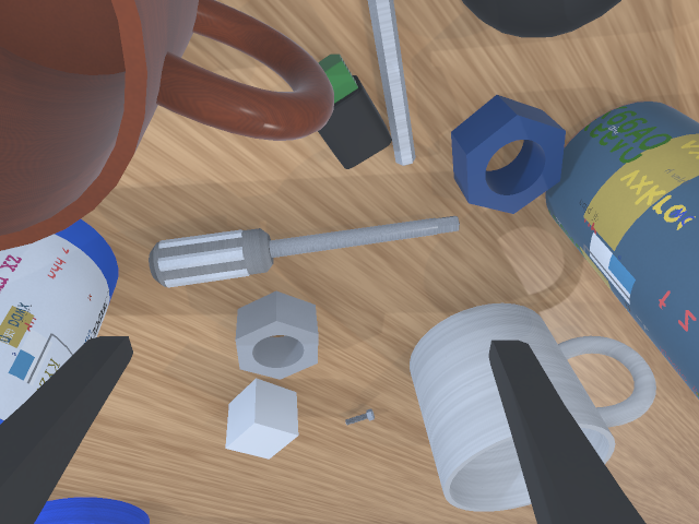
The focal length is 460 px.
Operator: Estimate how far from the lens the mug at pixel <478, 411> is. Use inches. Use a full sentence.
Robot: Along the camera's viewing axis, the mug at pixel <478, 411> is 8 inches out.
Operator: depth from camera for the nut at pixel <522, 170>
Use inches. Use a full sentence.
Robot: The distance from the camera to the nut at pixel <522, 170> is 7 inches.
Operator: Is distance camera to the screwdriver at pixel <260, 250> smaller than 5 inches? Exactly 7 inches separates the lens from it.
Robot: no
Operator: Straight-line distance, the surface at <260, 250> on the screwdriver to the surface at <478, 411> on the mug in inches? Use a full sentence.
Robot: Taking depth into account, the surface at <260, 250> on the screwdriver and the surface at <478, 411> on the mug are 5 inches apart.
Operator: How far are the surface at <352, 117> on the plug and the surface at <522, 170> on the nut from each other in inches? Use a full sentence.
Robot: The segment joining the surface at <352, 117> on the plug and the surface at <522, 170> on the nut has a length of 3 inches.
